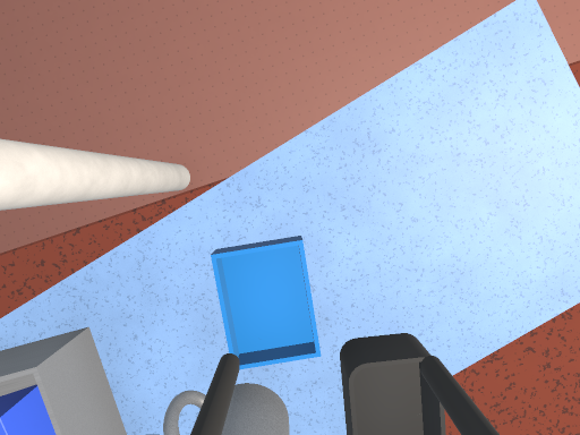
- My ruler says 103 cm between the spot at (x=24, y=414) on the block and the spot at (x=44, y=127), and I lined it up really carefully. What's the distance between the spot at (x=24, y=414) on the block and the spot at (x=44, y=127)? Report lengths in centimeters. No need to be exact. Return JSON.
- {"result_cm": 103}
